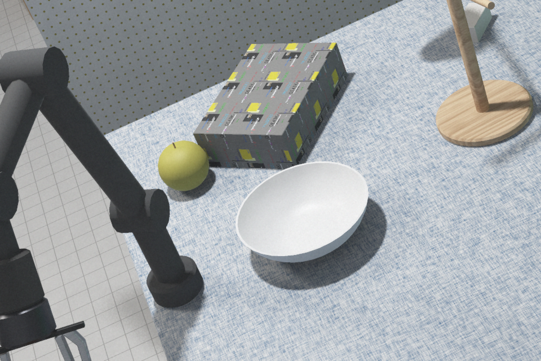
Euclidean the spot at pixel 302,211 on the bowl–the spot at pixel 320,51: 0.3 meters.
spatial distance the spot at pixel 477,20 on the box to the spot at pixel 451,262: 0.49 meters.
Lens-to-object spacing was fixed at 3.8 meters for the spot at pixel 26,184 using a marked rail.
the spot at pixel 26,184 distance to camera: 3.8 meters.
